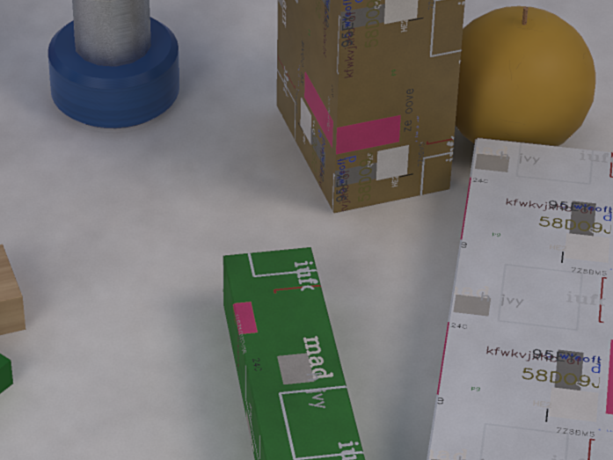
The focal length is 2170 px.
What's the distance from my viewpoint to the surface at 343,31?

approximately 1086mm

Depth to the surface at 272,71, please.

approximately 1259mm

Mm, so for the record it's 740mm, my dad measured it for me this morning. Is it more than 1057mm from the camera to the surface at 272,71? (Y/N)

N

